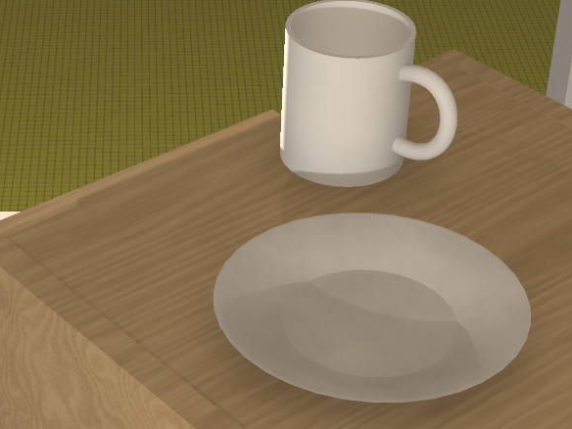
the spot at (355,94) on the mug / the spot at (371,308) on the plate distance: 5.4 inches
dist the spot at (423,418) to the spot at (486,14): 117.7 inches
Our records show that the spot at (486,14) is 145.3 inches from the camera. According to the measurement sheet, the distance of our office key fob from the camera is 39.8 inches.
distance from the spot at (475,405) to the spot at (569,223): 6.9 inches
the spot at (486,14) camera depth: 145.3 inches
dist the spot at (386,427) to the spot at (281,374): 2.2 inches
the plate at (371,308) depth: 33.2 inches
